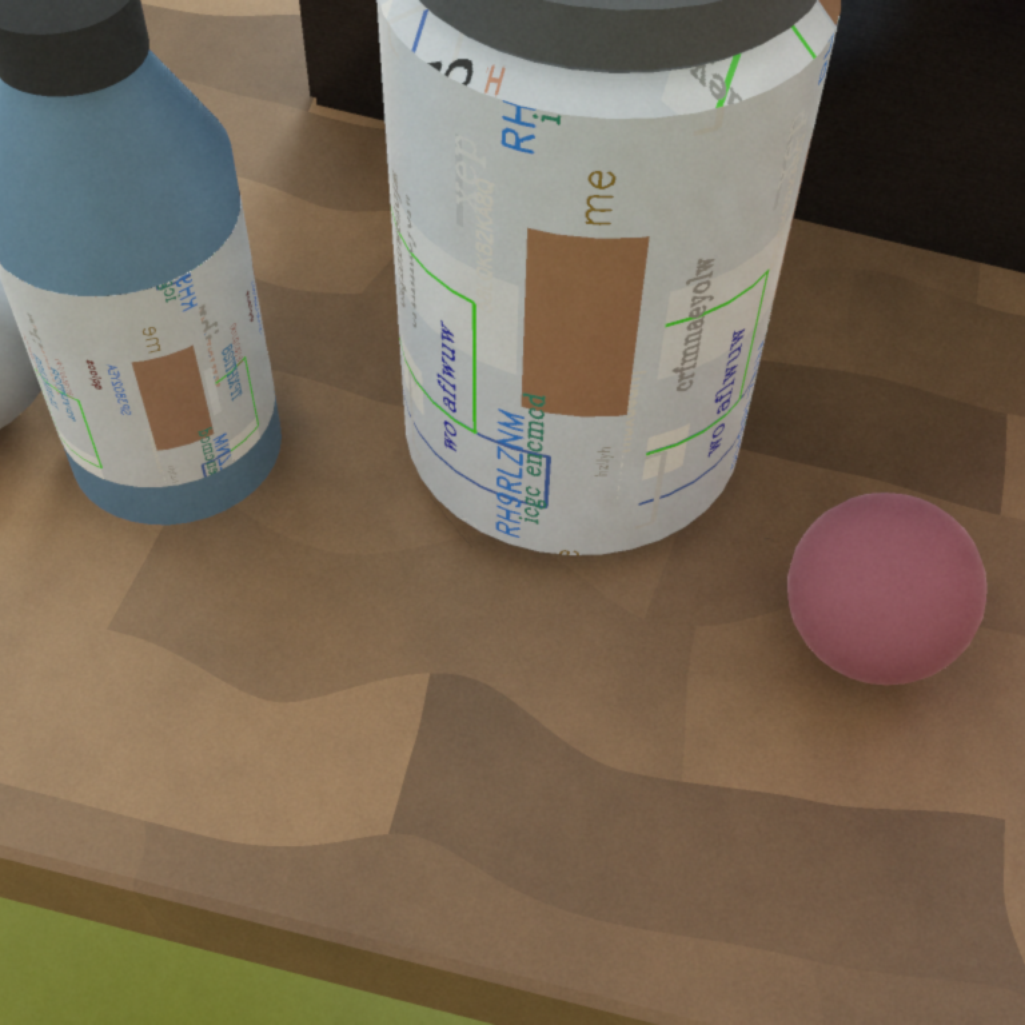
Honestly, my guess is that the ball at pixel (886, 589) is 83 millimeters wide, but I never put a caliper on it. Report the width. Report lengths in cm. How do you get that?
Depth ≈ 29.1 cm
Opposite edges: (817, 519), (956, 658)
Size in the image = √((956 − 817)² + (658 − 519)²) = 197 px
Focal length ≈ 1350 px
True size = depth × size in the image ÷ focal length = 29.1 × 197 ÷ 1350 = 4.2 cm
